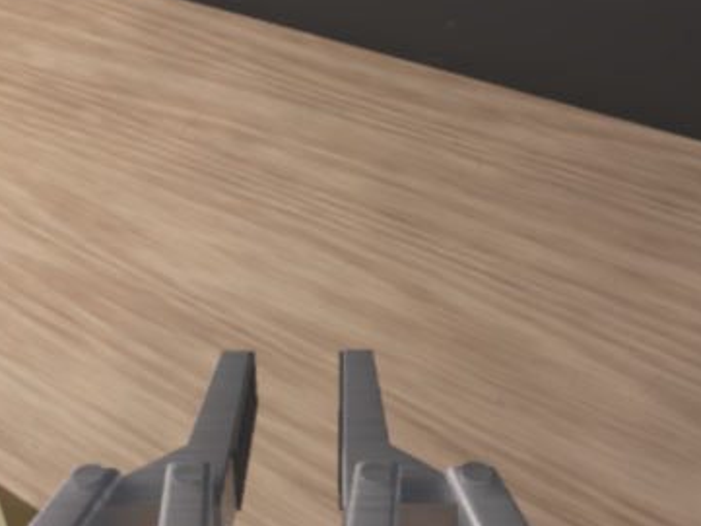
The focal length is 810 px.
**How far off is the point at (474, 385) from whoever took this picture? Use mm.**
321 mm

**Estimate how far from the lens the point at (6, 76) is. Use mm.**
482 mm

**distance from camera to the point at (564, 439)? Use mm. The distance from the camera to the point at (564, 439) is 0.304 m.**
304 mm

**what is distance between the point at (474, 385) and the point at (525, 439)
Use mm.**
29 mm

